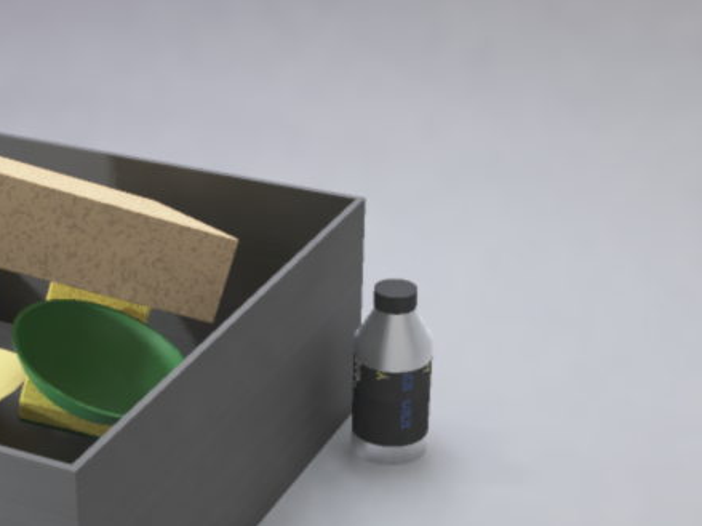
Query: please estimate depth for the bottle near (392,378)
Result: 1150 mm
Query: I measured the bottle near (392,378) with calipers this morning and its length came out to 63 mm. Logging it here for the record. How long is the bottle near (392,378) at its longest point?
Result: 63 mm
